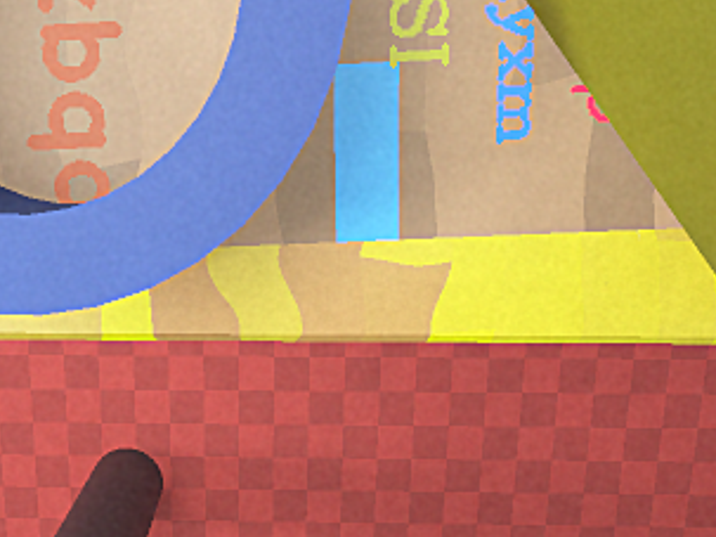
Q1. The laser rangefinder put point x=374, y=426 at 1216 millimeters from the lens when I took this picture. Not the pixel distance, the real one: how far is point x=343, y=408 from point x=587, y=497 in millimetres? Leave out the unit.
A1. 385

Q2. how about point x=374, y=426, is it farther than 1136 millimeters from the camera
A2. Yes

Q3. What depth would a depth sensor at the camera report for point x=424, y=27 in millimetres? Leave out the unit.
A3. 222

